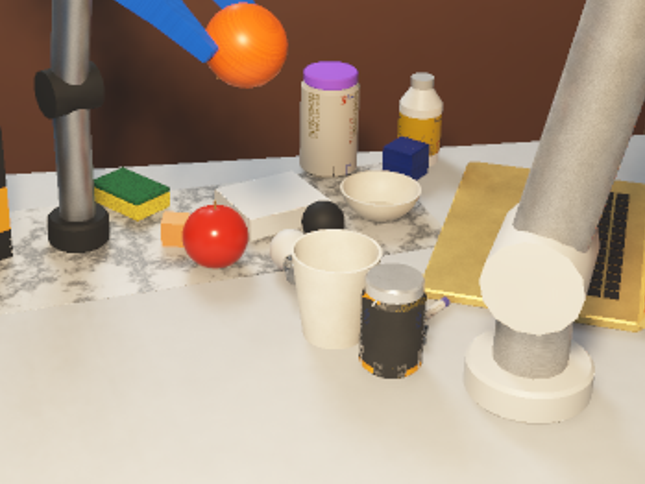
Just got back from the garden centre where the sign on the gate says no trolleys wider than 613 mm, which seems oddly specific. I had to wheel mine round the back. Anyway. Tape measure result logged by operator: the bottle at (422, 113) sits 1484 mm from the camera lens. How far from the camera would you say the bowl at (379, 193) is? About 1429 mm.
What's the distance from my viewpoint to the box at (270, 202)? About 1366 mm.
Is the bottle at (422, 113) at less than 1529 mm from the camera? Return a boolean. True
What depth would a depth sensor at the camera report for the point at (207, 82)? About 1817 mm.
